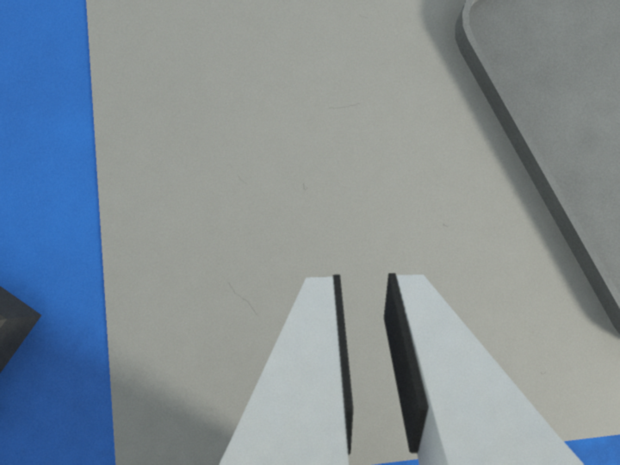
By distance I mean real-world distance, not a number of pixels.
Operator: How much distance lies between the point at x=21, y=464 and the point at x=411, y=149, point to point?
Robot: 20.5cm.
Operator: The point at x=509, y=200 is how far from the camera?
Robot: 19cm.
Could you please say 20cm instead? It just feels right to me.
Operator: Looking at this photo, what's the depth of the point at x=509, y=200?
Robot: 19cm.
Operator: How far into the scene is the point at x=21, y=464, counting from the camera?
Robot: 18cm.
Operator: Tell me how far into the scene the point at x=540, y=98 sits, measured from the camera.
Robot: 19.2cm.
